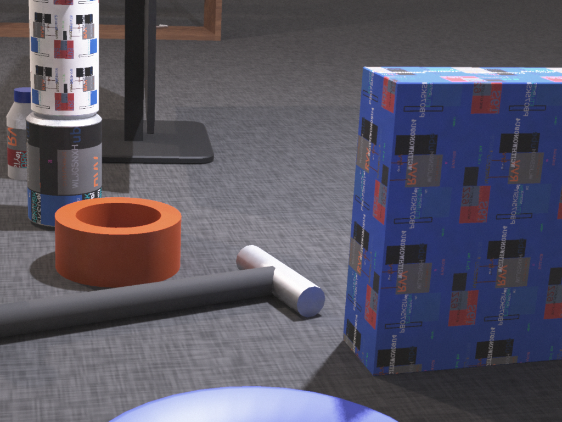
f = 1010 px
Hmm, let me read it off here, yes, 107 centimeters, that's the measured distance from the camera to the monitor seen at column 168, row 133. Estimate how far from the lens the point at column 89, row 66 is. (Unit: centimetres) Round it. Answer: The depth of the point at column 89, row 66 is 75 centimeters.
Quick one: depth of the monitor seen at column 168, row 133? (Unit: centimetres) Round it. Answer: Measured from the camera, the monitor seen at column 168, row 133 is 107 centimeters away.
